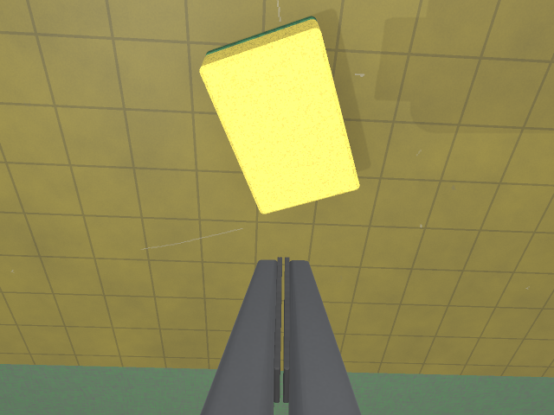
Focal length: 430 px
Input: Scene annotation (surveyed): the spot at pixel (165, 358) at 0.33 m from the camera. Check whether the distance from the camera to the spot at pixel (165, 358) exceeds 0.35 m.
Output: No
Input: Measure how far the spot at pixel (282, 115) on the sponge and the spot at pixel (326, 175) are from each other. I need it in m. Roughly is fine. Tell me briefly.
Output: 0.04 m
